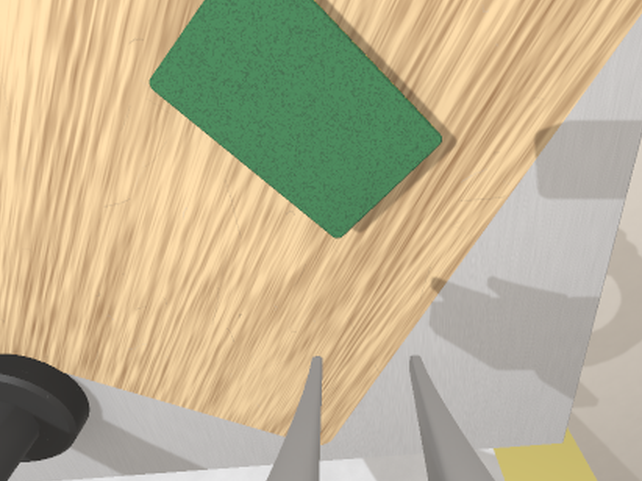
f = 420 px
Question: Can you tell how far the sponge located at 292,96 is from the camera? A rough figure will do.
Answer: approximately 0.18 meters

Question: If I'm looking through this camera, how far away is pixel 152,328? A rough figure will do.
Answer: approximately 0.28 meters

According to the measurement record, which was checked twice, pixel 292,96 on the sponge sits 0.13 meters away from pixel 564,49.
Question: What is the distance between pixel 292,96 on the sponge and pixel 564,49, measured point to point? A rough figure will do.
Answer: 0.13 meters

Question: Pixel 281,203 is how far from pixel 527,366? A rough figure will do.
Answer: approximately 0.21 meters

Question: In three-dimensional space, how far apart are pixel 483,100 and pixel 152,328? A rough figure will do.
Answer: approximately 0.24 meters

